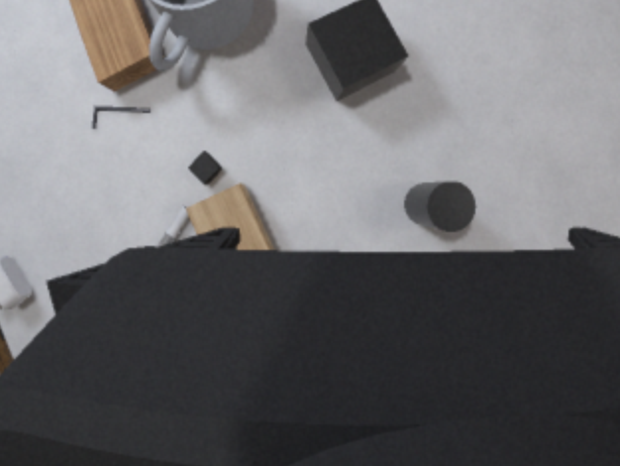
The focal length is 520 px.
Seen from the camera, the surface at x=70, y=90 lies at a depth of 17.2 inches.
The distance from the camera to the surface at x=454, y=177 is 18 inches.
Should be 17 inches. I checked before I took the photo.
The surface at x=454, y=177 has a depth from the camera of 17 inches.
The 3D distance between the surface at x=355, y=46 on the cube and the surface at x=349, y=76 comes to 0.9 inches.
